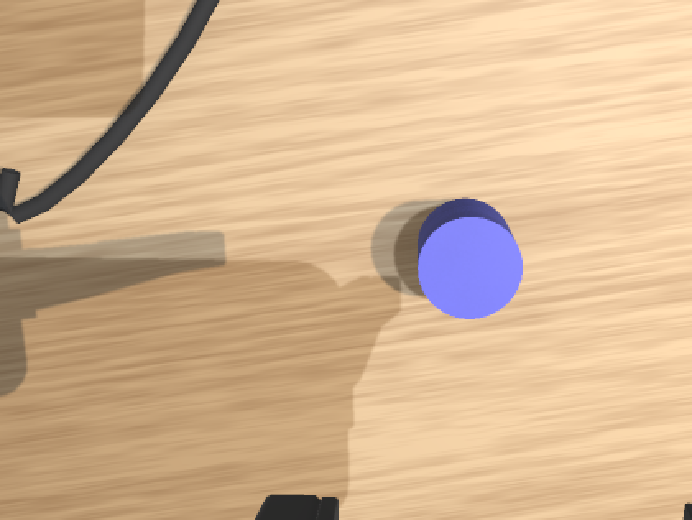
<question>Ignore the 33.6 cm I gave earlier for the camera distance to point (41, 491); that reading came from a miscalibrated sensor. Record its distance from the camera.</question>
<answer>34.8 cm.</answer>
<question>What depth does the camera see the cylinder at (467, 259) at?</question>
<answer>28.2 cm.</answer>
